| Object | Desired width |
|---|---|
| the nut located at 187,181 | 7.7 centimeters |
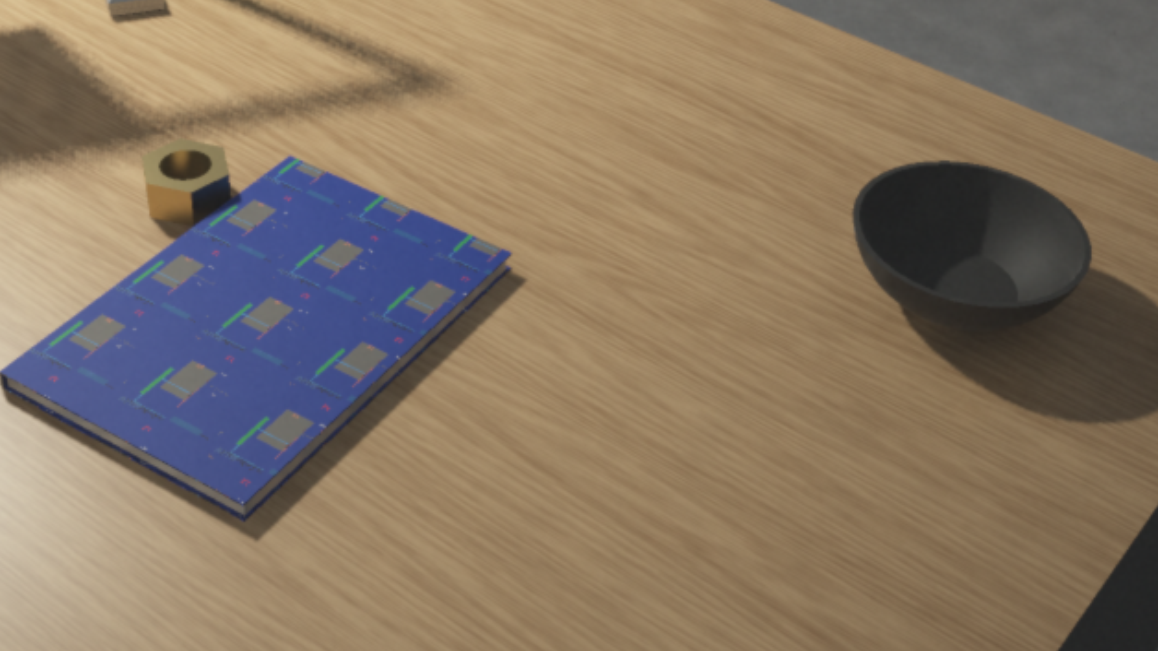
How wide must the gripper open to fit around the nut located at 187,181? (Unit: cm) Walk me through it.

Distance from the camera ≈ 80.2 cm
Edges: (145, 187), (230, 177)
Apparent size = √((230 − 145)² + (187 − 177)²) = 86 px
Focal length ≈ 1710 px
True size = distance from the camera × apparent size / focal length = 80.2 × 86 / 1710 = 4.0 cm
